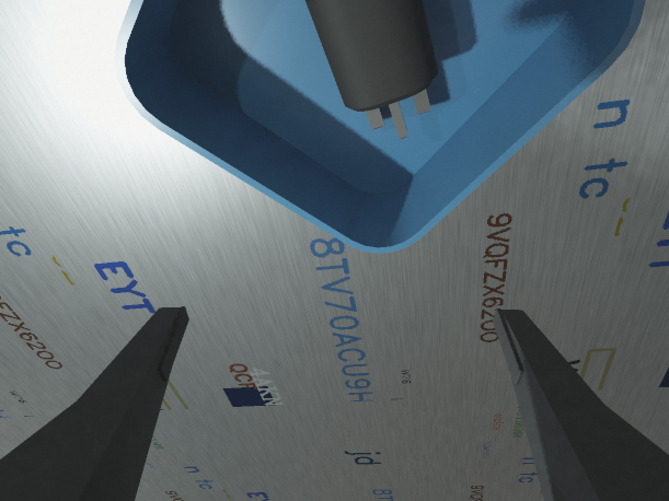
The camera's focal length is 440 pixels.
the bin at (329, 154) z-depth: 23 cm
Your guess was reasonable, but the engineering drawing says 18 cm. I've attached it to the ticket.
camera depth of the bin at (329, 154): 18 cm
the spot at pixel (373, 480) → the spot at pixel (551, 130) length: 31 cm
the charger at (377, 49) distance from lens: 13 cm
